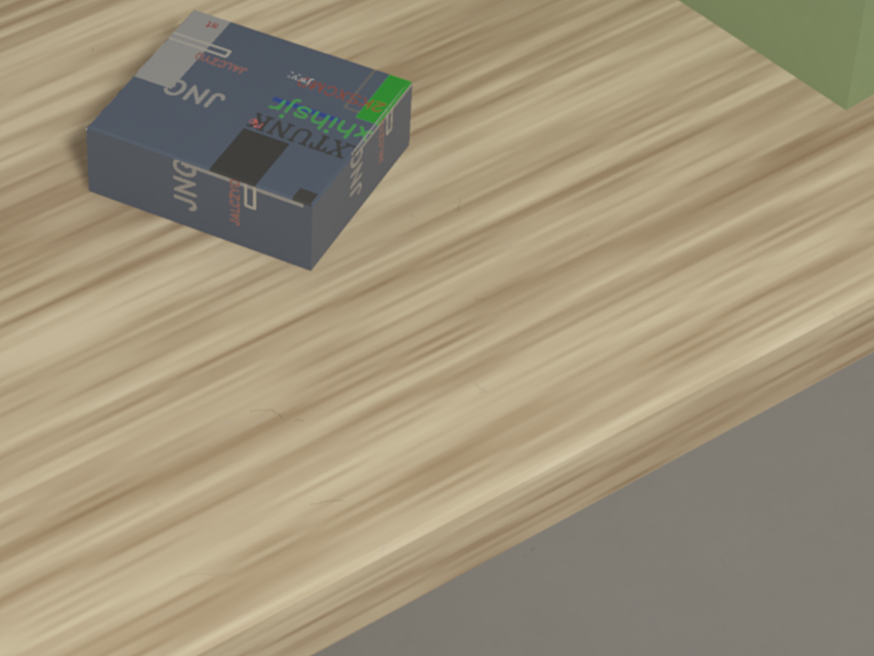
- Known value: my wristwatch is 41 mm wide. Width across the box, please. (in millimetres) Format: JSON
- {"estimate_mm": 86}
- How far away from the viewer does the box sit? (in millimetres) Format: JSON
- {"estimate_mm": 915}
